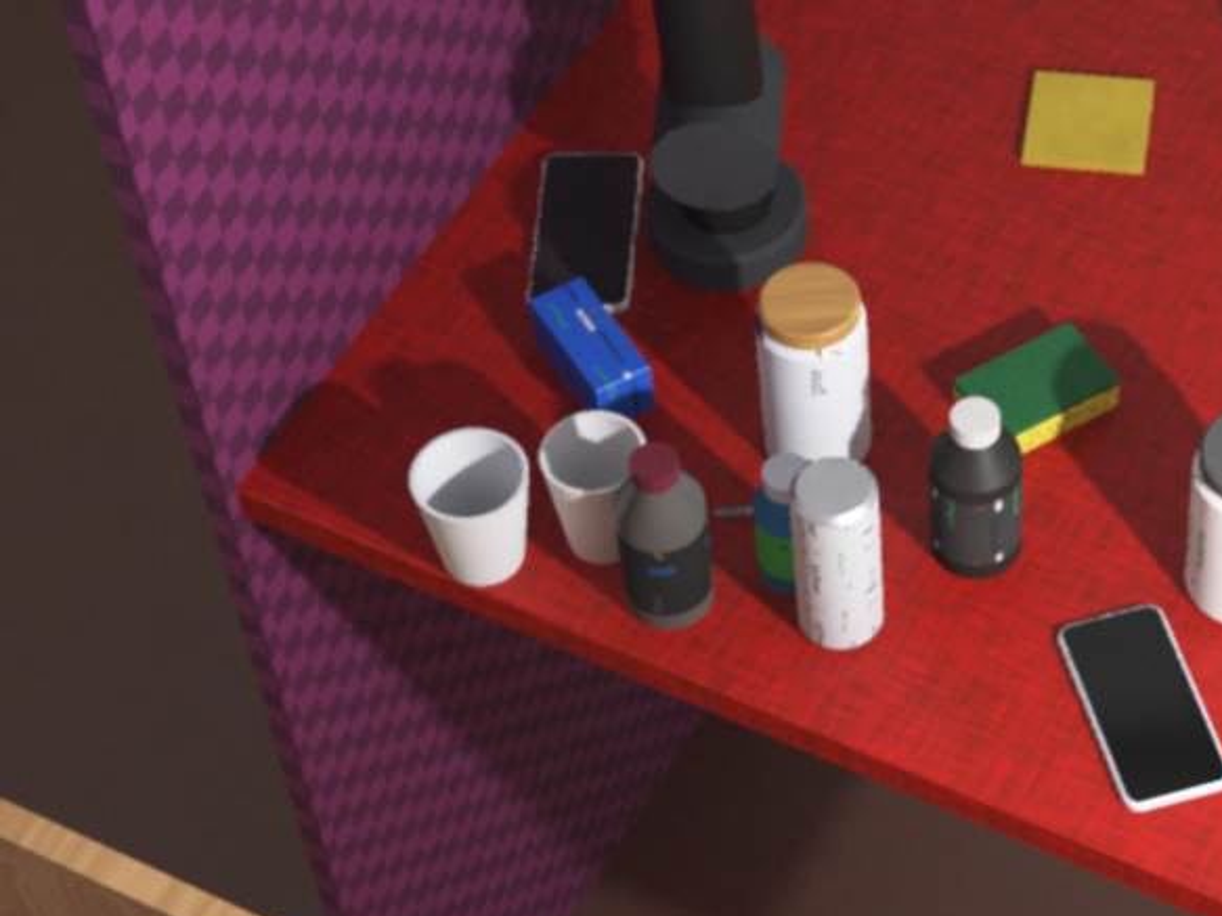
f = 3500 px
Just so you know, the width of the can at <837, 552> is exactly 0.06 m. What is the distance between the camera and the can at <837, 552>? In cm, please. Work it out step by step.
Real size ~ 6.0 cm (given)
Edge pixels: (794, 555), (878, 551)
Size in the image = sqrt((878 - 794)**2 + (555 - 551)**2) = 84 px
Depth = focal length * real size / size in the image = 3500 * 6.0 / 84 = 250.0 cm
